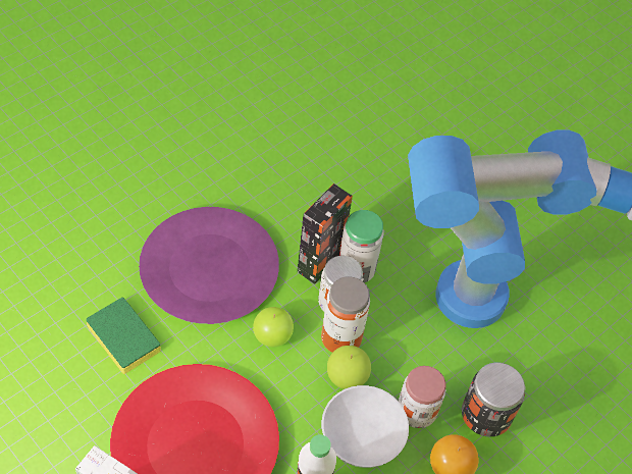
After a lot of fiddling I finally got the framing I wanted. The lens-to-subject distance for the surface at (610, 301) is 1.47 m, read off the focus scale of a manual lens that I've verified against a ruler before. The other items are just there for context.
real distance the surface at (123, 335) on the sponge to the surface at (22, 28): 0.59 m.
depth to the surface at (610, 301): 1.47 m.
